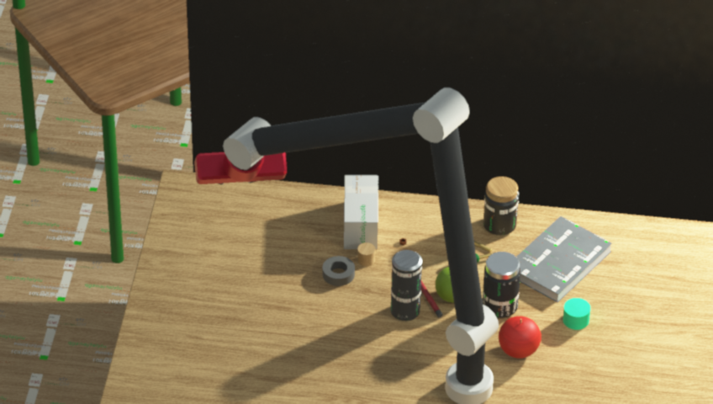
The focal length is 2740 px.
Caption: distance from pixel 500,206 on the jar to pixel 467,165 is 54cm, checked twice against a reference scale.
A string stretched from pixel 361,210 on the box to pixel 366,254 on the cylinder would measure 8cm.
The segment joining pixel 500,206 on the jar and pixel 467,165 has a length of 54cm.
